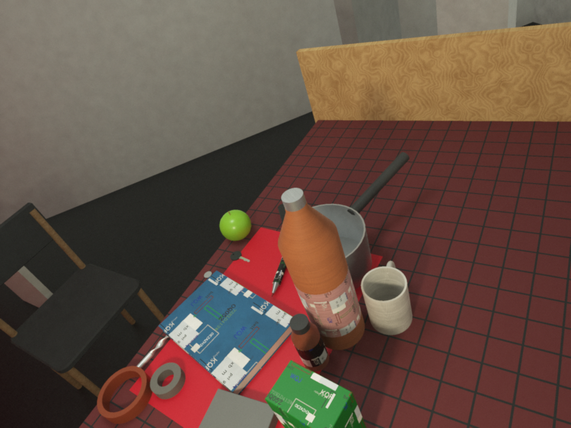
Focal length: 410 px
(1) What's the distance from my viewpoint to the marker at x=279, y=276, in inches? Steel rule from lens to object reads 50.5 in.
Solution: 50.5 in
